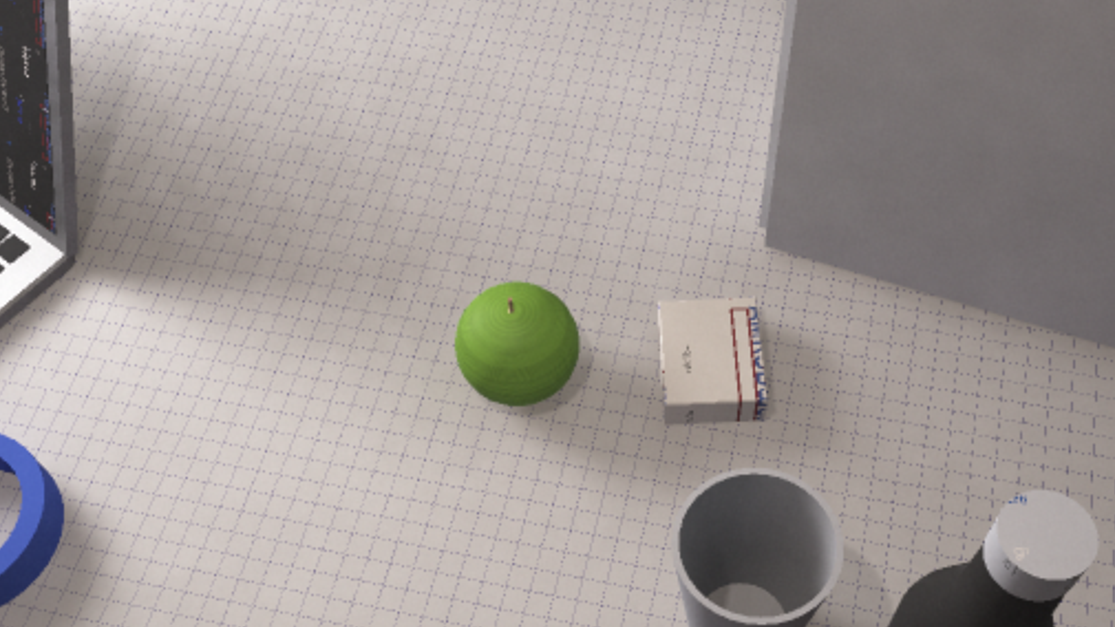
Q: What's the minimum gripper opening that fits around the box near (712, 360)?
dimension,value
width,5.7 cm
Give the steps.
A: Physical span ≈ 5.7 cm (as stated)
So the width is 5.7 cm.
